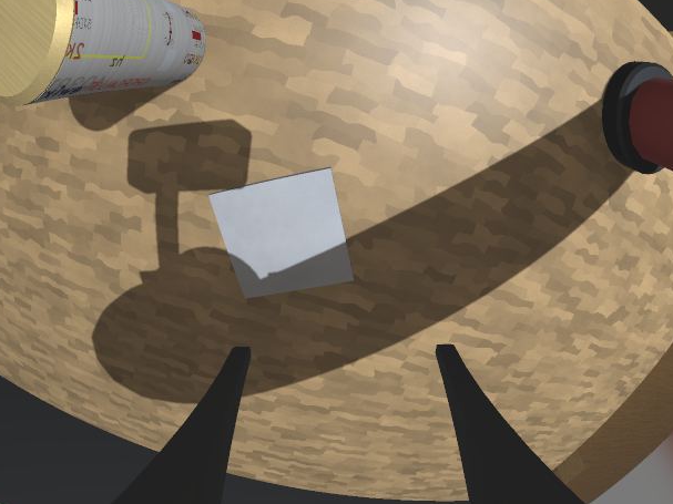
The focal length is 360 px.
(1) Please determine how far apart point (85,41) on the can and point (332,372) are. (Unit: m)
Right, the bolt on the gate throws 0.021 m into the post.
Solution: 0.296 m
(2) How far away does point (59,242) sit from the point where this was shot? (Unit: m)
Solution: 0.247 m
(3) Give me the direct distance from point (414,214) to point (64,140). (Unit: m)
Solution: 0.27 m
